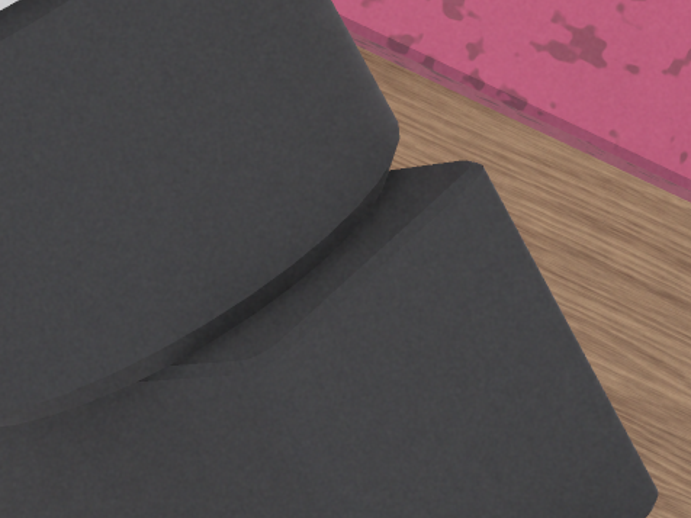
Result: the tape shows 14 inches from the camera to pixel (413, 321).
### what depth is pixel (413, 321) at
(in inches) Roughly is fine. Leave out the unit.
14

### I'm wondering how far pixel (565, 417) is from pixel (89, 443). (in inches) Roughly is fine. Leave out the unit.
2

